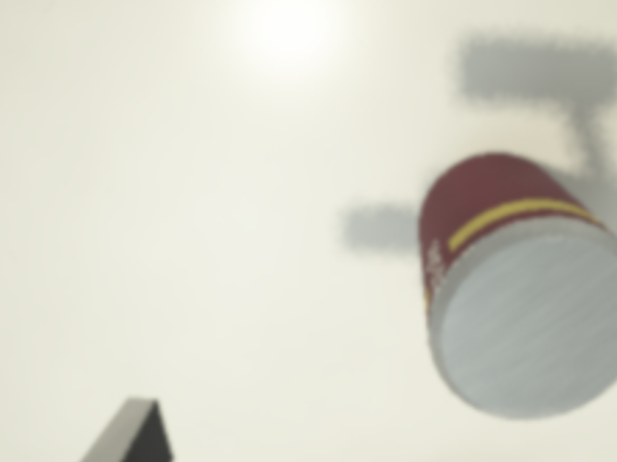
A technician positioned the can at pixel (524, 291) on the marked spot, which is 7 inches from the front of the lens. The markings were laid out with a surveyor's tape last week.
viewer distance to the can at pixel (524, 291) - 7 inches.
